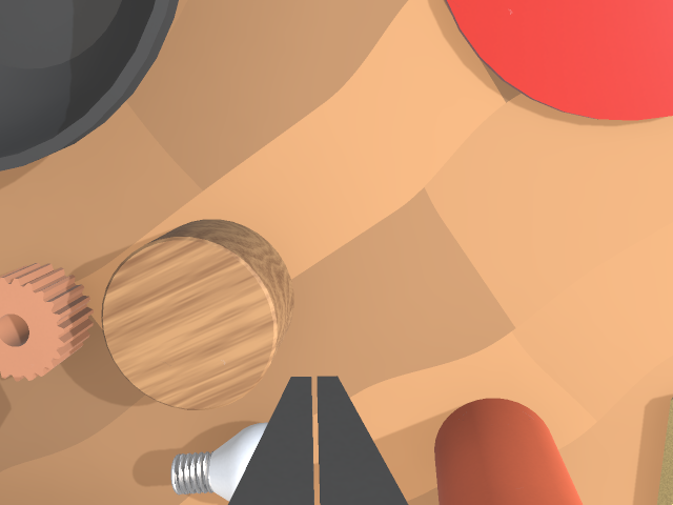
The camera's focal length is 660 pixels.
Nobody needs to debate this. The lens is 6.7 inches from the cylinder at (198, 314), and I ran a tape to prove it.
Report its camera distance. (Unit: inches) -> 6.7 inches.
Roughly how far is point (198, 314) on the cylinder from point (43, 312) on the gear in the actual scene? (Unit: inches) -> 2 inches.
